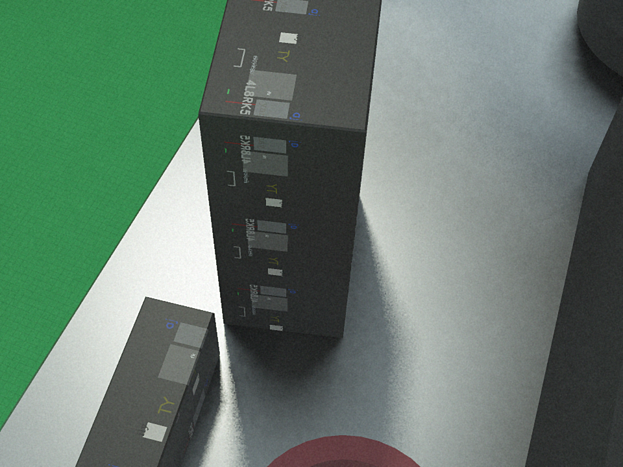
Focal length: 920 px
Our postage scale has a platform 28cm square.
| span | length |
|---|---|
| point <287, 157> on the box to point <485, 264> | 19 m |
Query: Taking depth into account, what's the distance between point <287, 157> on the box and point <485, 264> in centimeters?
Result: I think there's been a mix-up: it looks like 19.3cm, not 19 m.
